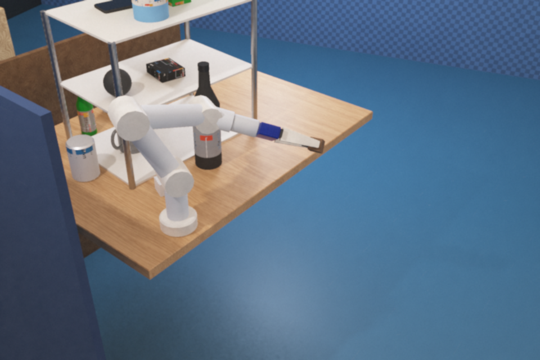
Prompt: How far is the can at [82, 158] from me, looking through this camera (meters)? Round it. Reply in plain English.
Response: It's about 1.6 meters away.

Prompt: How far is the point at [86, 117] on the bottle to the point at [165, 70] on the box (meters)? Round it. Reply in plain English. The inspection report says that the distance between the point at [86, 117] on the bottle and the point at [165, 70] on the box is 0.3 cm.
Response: About 0.3 meters, going by the photo. Is 0.3 cm a typo?

